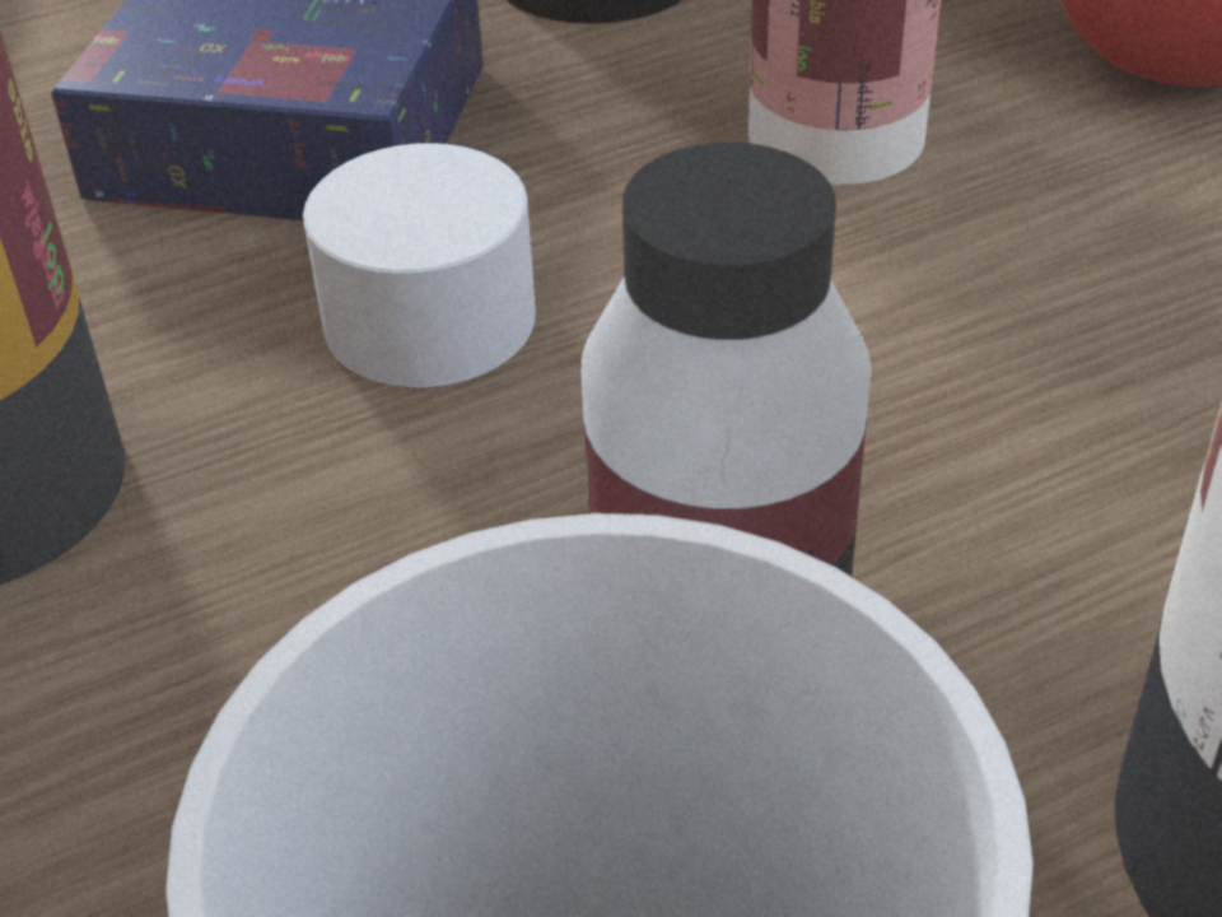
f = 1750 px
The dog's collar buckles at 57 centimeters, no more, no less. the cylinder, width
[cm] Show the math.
Distance ≈ 35.9 cm
Endpoints: (314, 277), (530, 253)
Size in the image = √((530 − 314)² + (277 − 253)²) = 217 px
True size = distance × size in the image ÷ focal length = 35.9 × 217 ÷ 1750 = 4.5 cm
